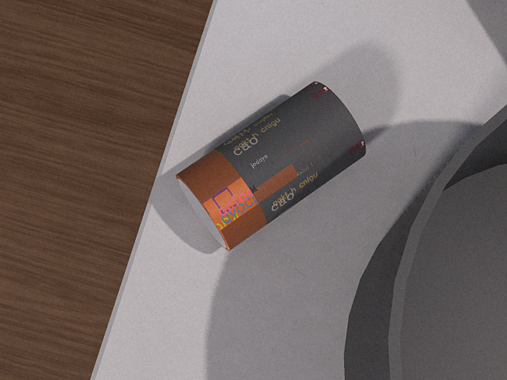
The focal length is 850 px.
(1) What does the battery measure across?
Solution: 3.2cm
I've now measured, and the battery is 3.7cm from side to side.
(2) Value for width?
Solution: 3.7cm
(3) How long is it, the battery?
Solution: 7.4cm
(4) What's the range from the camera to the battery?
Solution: 33.4cm
